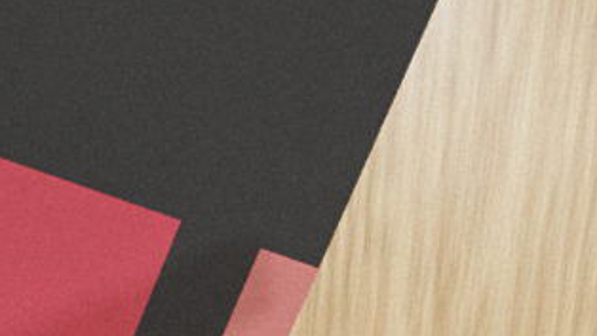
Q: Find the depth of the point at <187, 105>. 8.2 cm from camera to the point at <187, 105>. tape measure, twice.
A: 8.2 cm.
